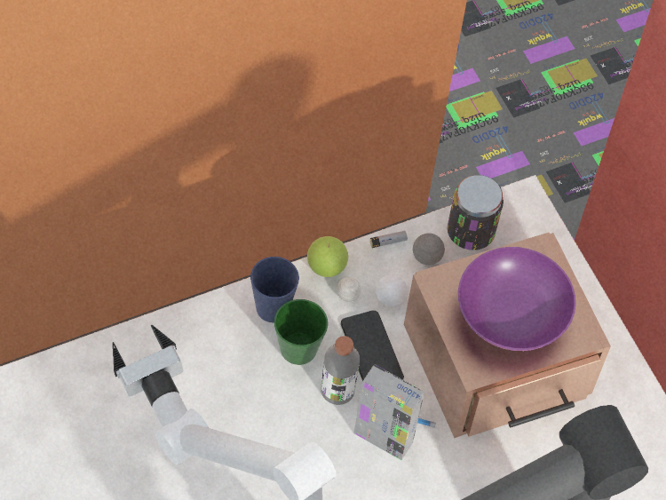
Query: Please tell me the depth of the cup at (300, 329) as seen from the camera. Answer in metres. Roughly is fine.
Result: 3.2
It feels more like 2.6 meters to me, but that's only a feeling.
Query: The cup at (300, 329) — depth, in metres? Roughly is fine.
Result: 3.2
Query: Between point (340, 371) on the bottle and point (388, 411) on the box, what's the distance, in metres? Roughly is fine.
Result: 0.1
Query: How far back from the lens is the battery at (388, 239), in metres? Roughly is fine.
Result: 3.3
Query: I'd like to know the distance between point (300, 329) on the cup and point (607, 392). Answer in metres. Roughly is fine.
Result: 0.5
